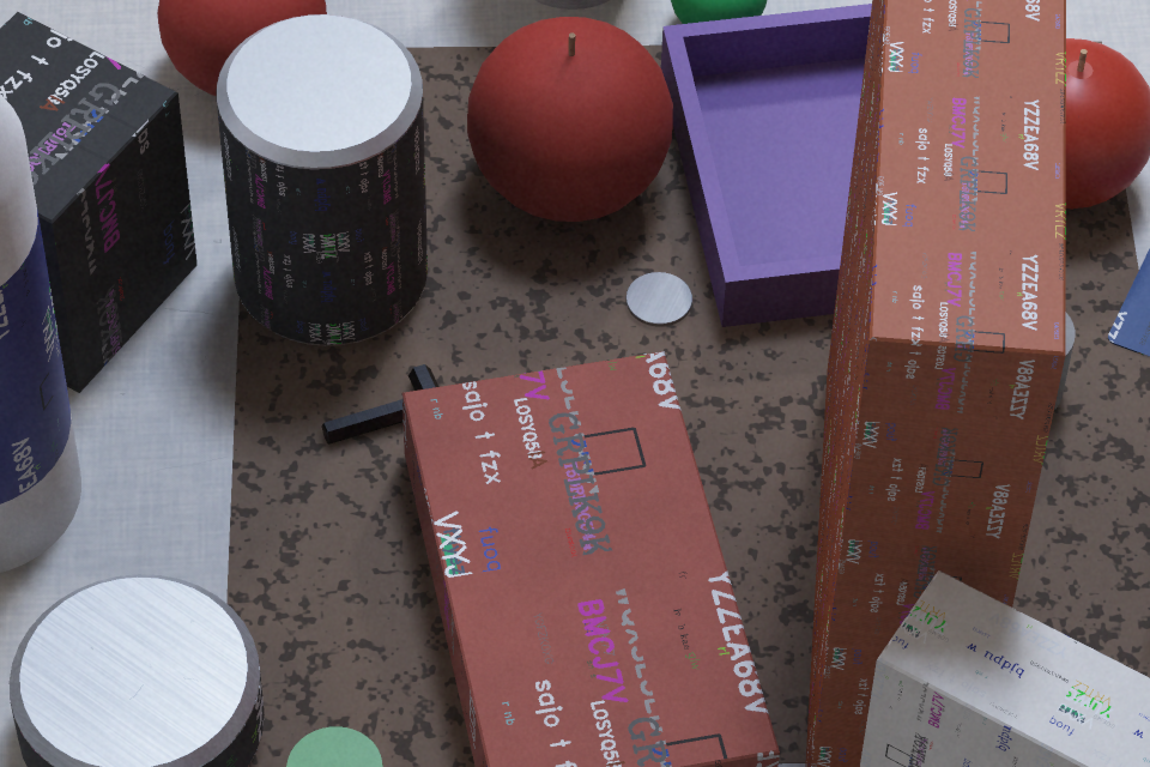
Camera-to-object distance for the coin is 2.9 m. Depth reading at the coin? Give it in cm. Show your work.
Depth = 290.0 cm (given)
Answer: 290.0 cm
